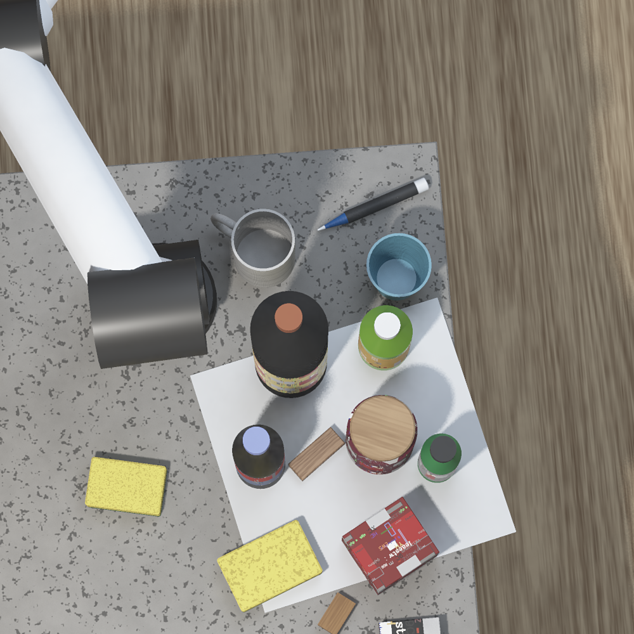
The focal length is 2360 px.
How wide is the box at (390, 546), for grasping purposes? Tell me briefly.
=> It measures about 0.09 m.
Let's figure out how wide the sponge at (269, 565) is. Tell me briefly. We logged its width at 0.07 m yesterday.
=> No need to estimate: it's 0.07 m.
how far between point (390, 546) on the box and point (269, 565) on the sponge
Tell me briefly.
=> I get 0.15 m.
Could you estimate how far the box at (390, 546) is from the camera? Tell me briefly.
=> It's 2.72 m away.
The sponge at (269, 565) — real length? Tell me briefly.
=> It's 0.1 m long.
